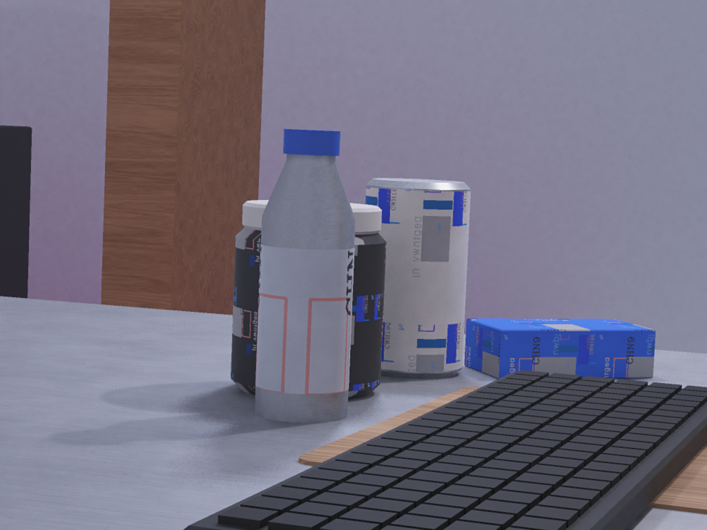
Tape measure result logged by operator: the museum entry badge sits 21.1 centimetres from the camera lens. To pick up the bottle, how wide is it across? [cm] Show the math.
Depth: about 89.4 cm
Edges: (259, 274), (353, 277)
Span in the image = sqrt((353 - 259)^2 + (277 - 274)^2) = 94 px
Focal length: about 1700 px
Physical span = depth * span in the image / focal length = 89.4 * 94 / 1700 = 4.9 cm
